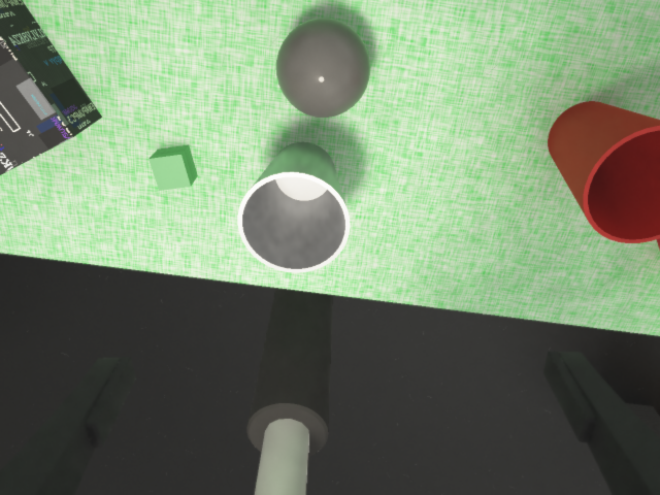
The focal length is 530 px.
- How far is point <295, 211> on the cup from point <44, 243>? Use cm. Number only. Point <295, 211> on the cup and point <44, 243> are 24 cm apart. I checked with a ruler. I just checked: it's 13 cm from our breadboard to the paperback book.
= 24
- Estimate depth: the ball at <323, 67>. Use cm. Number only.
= 33.7
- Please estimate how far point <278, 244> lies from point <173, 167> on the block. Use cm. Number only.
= 10.9
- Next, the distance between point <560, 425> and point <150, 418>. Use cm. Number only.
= 132.6
